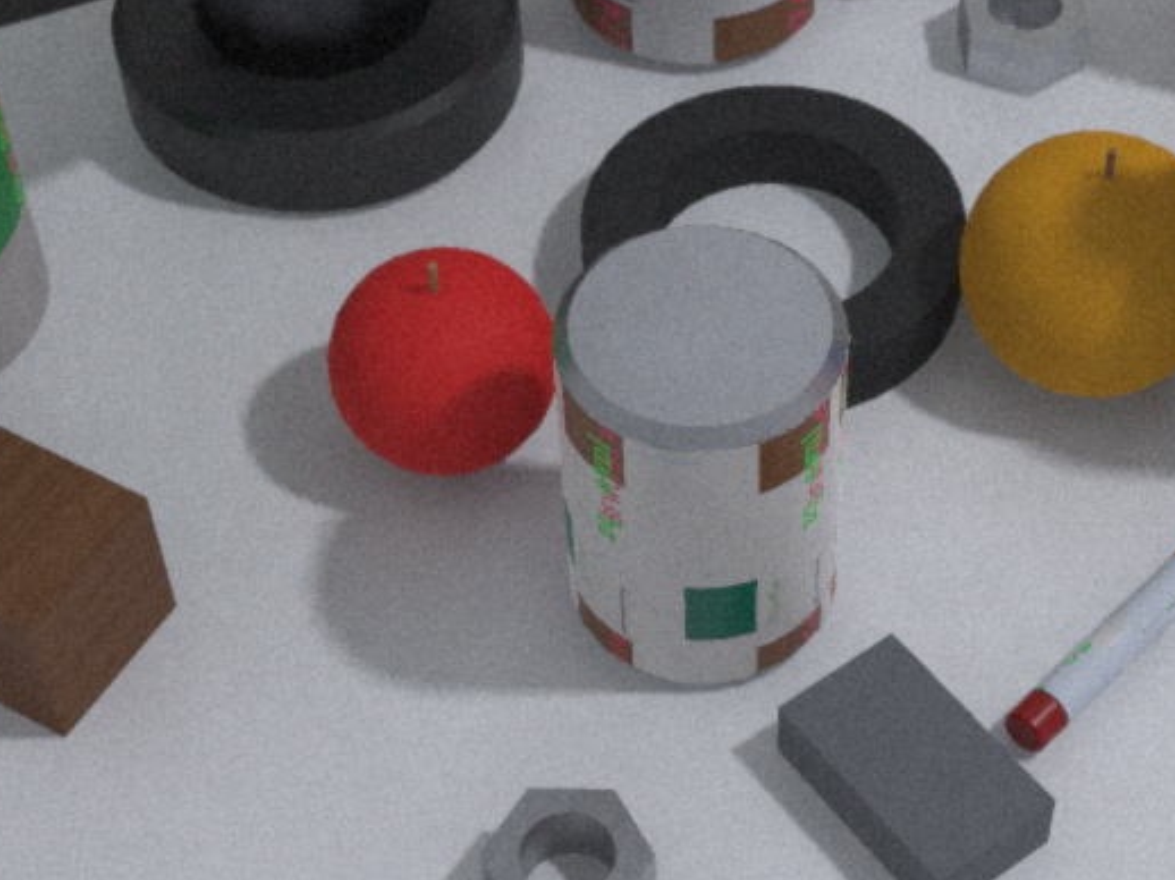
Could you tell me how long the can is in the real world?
around 12.5cm

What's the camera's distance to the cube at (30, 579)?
around 69.7cm

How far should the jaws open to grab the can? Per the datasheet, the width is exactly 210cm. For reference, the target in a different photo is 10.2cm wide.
I think there's been a mix-up: it looks like 7.1cm, not 210cm.

